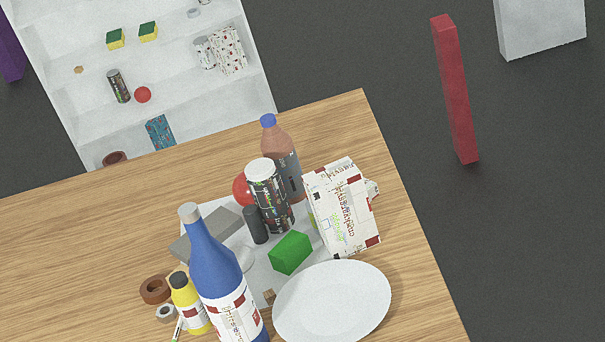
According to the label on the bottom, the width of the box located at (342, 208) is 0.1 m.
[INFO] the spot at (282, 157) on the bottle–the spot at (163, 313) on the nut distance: 0.37 m
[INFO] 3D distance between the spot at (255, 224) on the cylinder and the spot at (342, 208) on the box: 0.2 m
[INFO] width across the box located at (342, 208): 0.1 m
